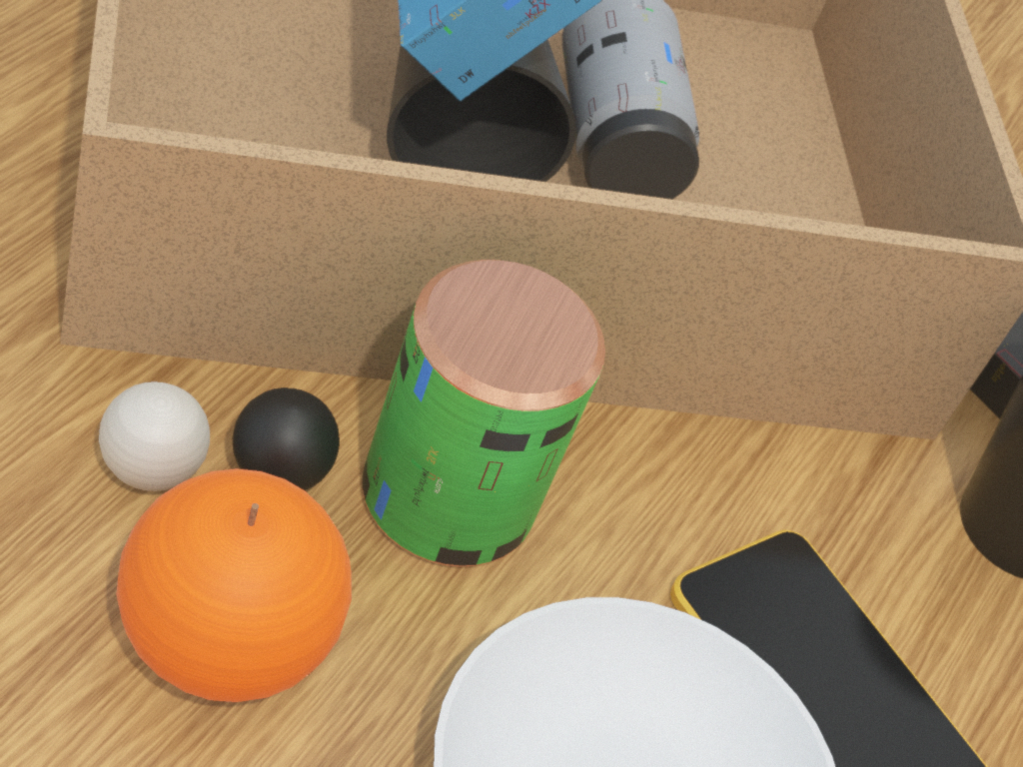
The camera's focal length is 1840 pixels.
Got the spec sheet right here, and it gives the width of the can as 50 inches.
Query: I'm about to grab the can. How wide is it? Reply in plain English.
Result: That 50 inches doesn't fit this picture. I'd estimate 3 inches.
